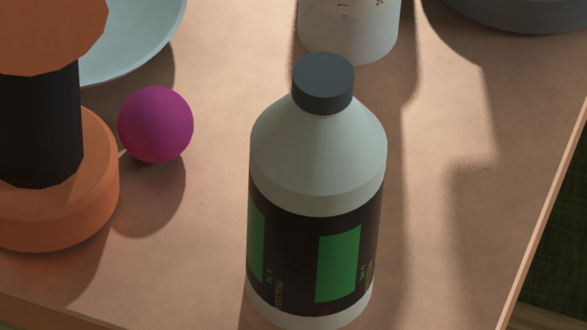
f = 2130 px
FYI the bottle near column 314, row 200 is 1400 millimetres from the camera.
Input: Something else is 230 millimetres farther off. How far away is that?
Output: 1630 millimetres.
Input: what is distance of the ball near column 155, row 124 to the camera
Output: Approx. 1569 millimetres.
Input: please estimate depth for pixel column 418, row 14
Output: Approx. 1723 millimetres.
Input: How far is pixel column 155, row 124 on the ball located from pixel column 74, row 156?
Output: Approx. 72 millimetres.
